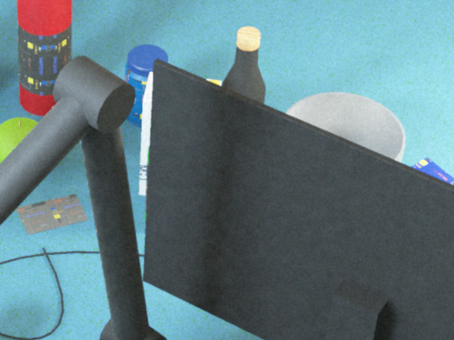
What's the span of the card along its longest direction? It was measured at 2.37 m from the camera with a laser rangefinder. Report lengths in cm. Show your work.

Depth ≈ 237.0 cm (given)
Edges: (22, 221), (81, 206)
Size in pixels = sqrt((81 - 22)^2 + (221 - 206)^2) = 61 px
Focal length ≈ 1740 px
True size = depth * size in pixels / focal length = 237.0 * 61 / 1740 = 8.3 cm
